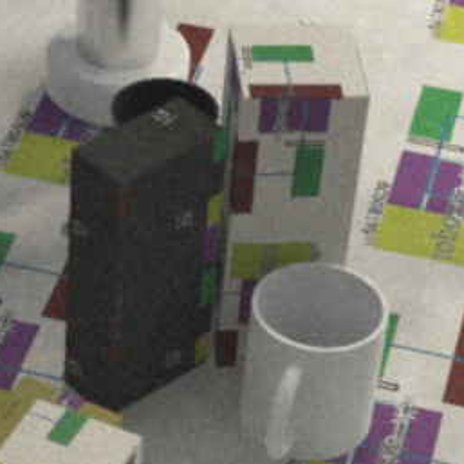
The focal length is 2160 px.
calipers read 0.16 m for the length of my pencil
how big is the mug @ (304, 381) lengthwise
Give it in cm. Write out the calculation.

Depth ≈ 128.3 cm
Edge pixels: (303, 459), (325, 263)
Apparent size = √((325 - 303)² + (459 - 263)²) = 197 px
Physical size = depth × apparent size / focal length = 128.3 × 197 / 2160 = 11.7 cm
